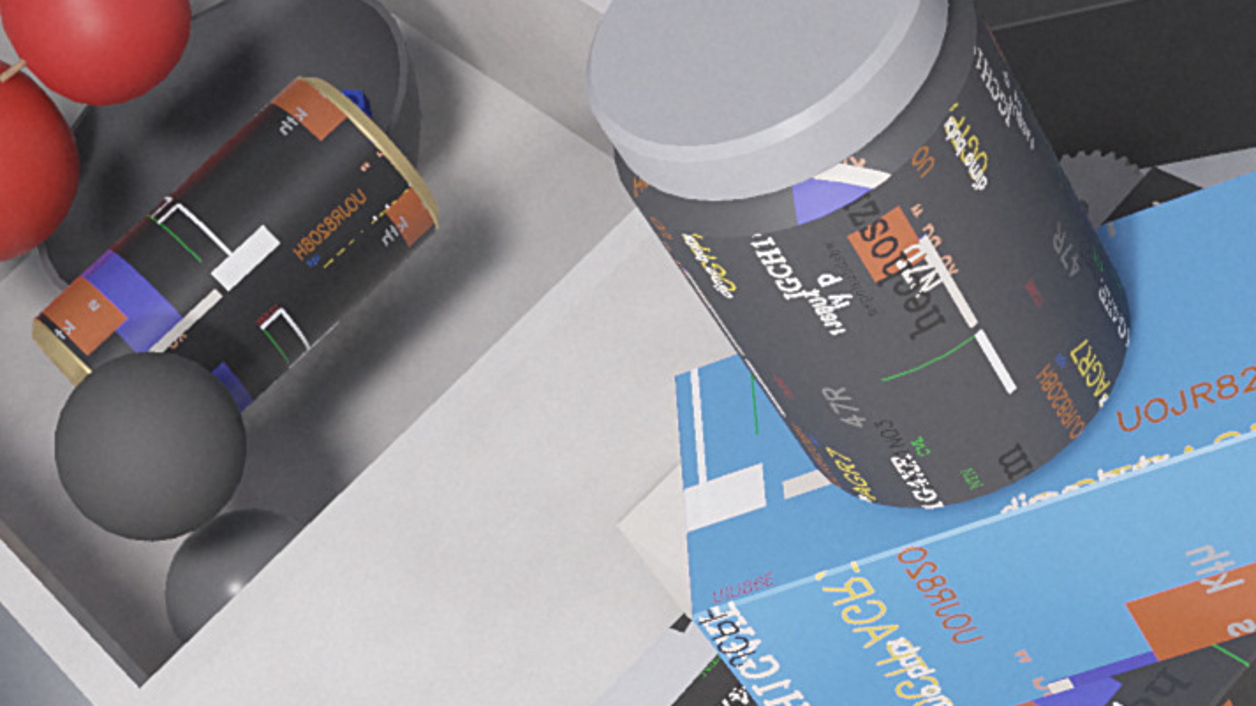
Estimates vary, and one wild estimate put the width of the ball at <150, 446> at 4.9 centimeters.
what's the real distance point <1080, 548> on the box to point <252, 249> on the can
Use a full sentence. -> The vector from point <1080, 548> on the box to point <252, 249> on the can has a length of 39.4 centimeters.
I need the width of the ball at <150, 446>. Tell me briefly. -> The ball at <150, 446> measures 5.5 centimeters across.
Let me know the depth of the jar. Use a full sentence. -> The range from the camera to the jar is 56.3 centimeters.
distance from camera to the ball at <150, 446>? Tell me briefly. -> The depth at the ball at <150, 446> is 90.2 centimeters.
